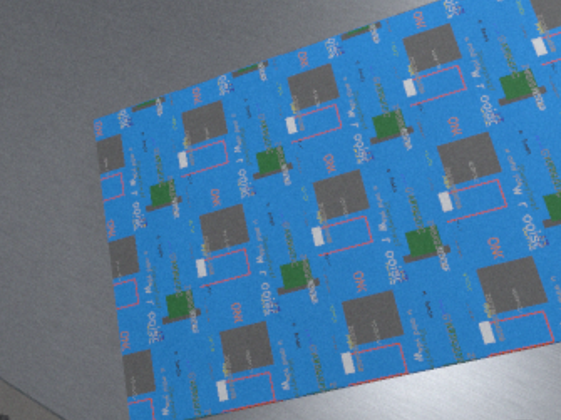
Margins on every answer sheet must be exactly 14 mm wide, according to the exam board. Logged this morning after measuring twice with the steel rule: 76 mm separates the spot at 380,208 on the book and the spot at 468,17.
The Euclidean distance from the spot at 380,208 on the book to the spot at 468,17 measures 76 mm.
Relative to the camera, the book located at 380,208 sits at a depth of 216 mm.
